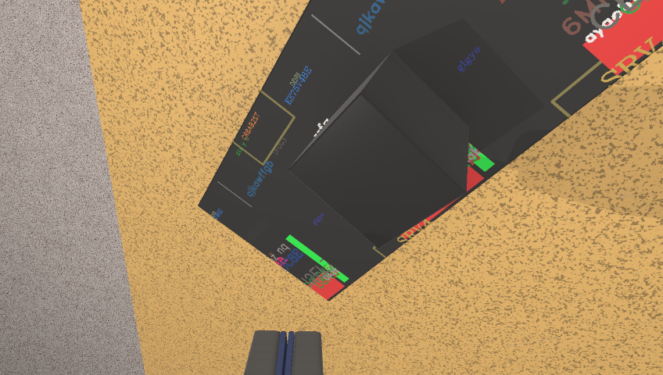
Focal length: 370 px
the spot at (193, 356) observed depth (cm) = 37.3
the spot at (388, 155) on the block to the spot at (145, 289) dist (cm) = 31.1
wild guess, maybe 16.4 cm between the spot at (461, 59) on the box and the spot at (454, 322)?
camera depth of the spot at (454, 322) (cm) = 22.7
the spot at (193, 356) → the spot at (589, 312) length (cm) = 34.7
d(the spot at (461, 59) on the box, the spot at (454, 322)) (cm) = 16.8
